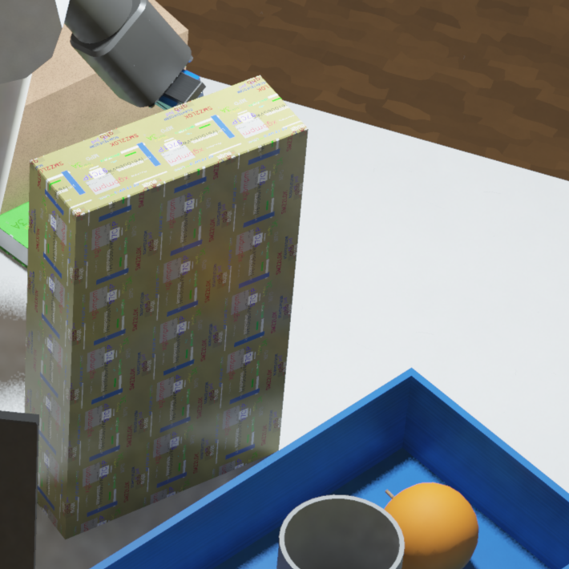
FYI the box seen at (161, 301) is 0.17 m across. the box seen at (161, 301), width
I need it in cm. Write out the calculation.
Actual span ~ 17.0 cm (from the question)
No estimate is needed, so the answer is 17.0 cm.
